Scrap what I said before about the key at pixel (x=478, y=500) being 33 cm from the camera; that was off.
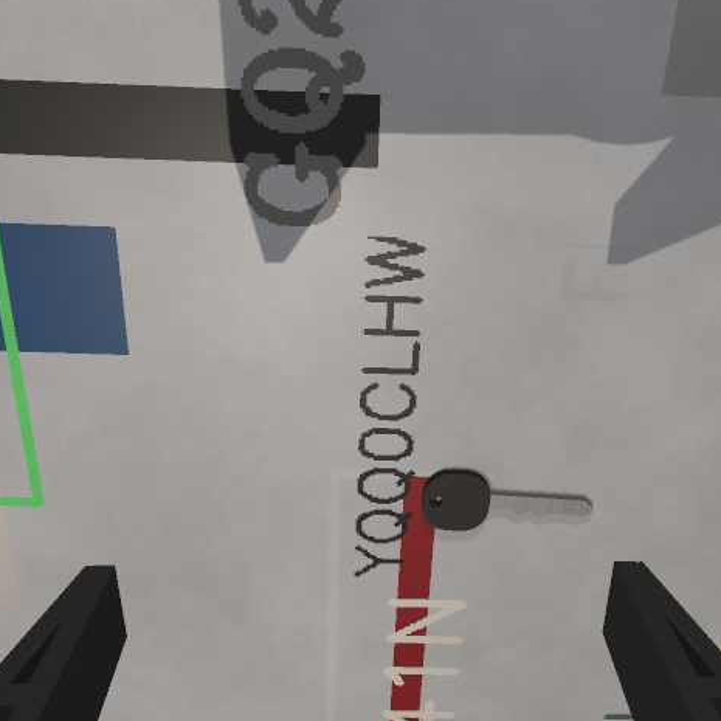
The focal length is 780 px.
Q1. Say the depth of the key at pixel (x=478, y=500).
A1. About 23.9 cm

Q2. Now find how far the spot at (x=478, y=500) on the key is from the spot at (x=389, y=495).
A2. About 2.7 cm

